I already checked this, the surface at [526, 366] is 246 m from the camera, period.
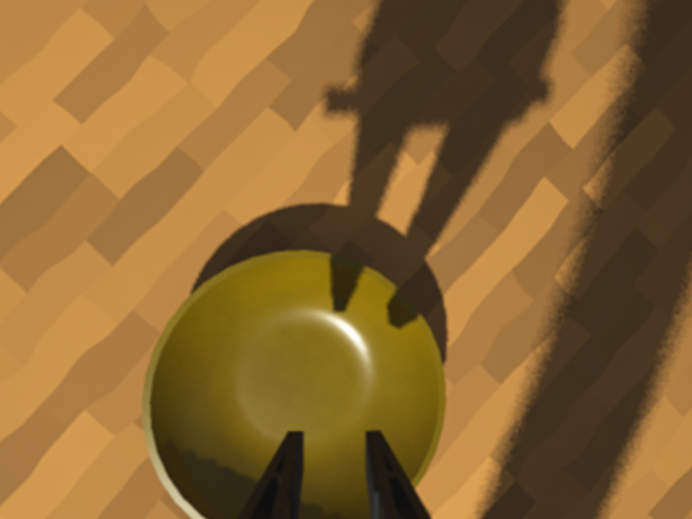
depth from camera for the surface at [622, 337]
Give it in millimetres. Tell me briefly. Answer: Estimated at 253 mm.
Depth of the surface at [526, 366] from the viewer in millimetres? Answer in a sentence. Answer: It looks closer to 246 mm, so I'd double-check that 246 m.
